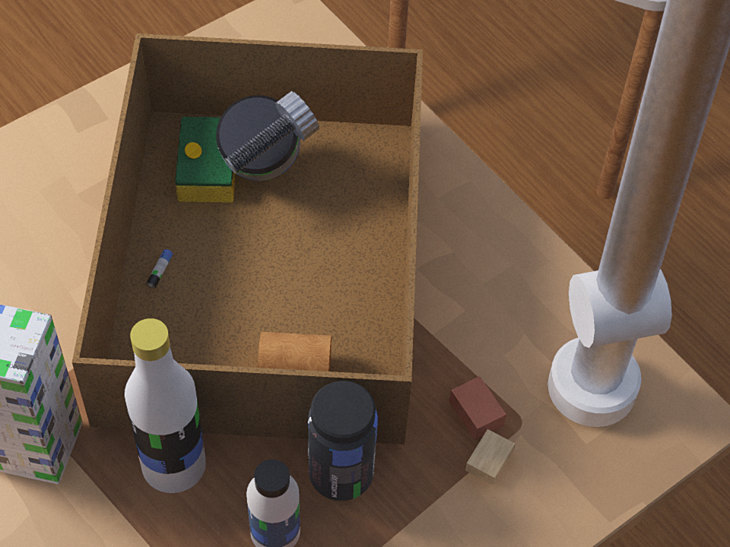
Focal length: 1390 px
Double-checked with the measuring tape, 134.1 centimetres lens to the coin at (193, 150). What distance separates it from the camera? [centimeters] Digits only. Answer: 134.1
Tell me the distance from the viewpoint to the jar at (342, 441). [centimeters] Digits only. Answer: 109
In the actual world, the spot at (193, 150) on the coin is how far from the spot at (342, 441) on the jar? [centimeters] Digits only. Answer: 38.3
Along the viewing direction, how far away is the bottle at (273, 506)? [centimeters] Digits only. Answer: 108.5
